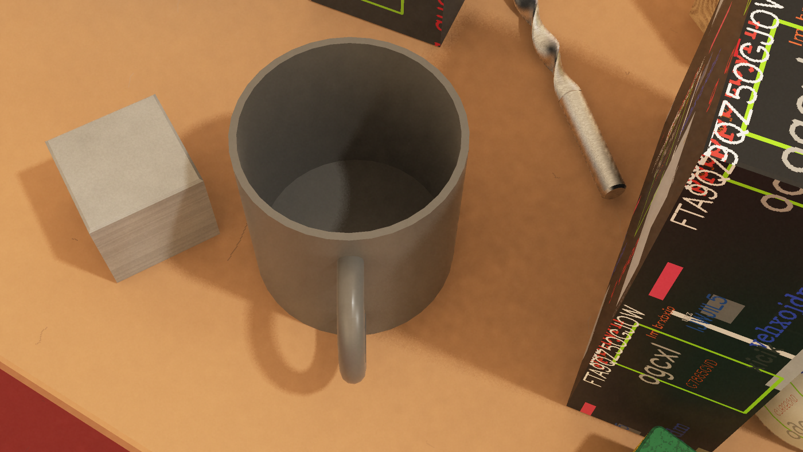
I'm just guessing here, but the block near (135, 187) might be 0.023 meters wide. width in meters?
0.05
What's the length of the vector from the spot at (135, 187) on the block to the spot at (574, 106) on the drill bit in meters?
0.209
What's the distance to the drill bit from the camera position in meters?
0.478
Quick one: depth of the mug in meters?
0.467
